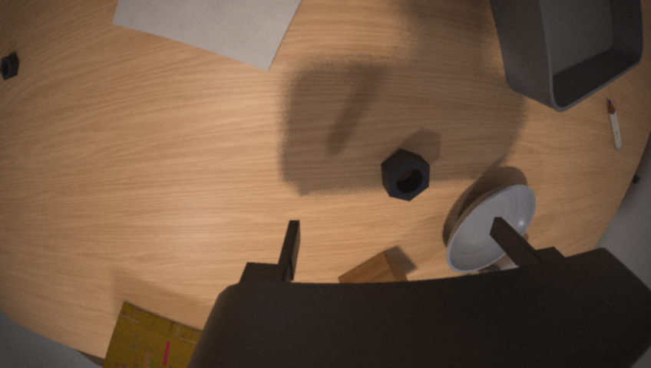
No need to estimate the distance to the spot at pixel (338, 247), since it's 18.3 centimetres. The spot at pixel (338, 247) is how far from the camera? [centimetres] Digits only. 18.3
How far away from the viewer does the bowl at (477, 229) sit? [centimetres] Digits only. 19.2
